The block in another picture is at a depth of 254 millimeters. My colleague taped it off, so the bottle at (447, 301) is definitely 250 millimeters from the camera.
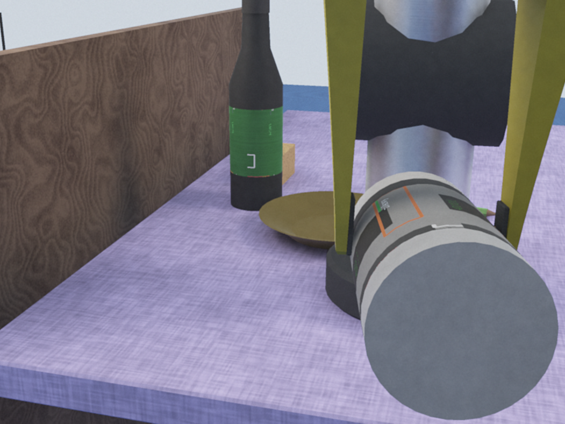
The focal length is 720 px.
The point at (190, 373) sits 587 millimeters from the camera.
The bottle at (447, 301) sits 250 millimeters from the camera.
